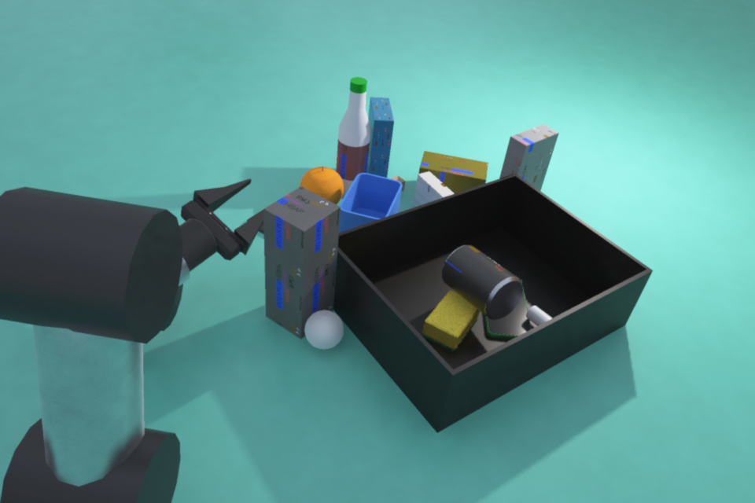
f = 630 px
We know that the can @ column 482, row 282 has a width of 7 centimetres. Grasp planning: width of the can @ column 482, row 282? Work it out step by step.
Physical size = 7.0 cm, as given
Answer: 7.0 cm
